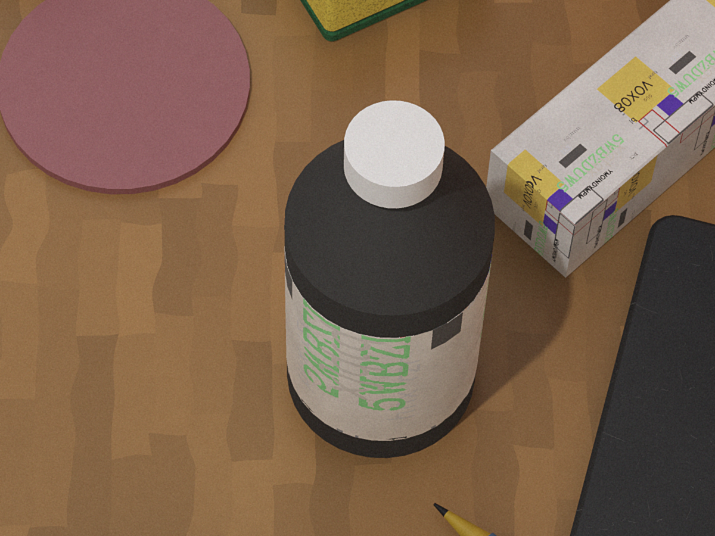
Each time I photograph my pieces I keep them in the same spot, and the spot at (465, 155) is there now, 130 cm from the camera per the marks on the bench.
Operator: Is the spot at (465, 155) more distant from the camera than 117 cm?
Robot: yep
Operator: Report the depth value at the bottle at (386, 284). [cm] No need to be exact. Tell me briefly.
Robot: Along the camera's viewing axis, the bottle at (386, 284) is 108 cm out.
